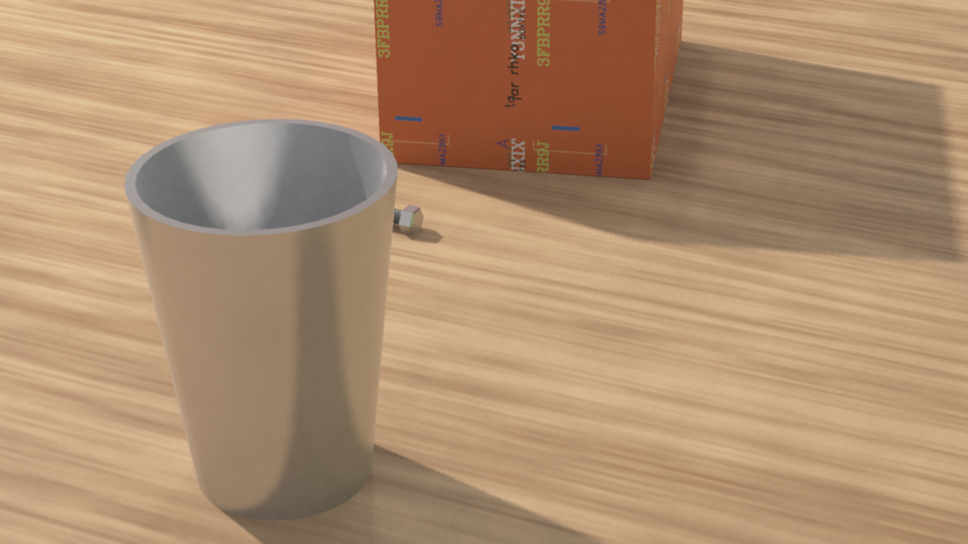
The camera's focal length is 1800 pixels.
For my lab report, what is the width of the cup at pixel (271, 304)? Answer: around 6.4 centimetres
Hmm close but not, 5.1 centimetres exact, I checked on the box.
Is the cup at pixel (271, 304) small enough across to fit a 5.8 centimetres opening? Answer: yep
